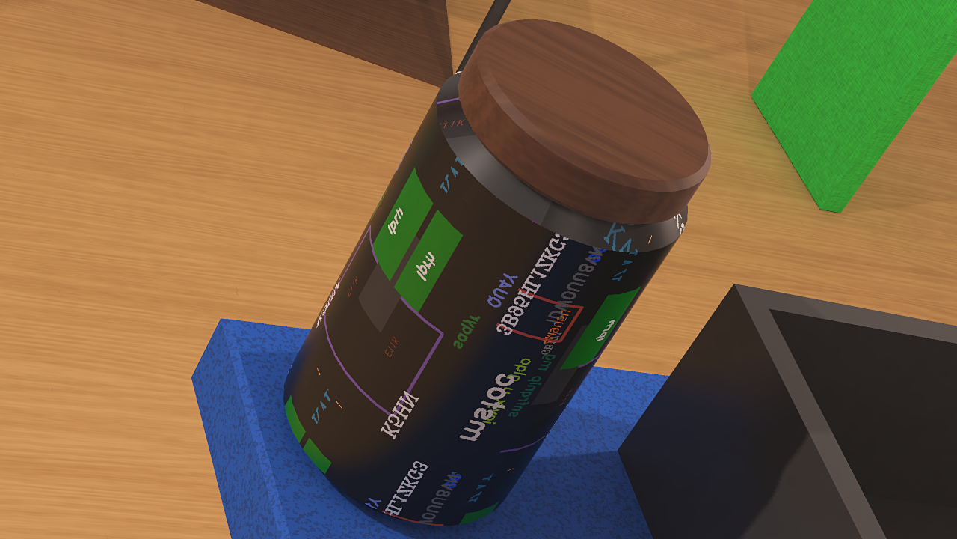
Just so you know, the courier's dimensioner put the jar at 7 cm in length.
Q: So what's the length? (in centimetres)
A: 7 cm
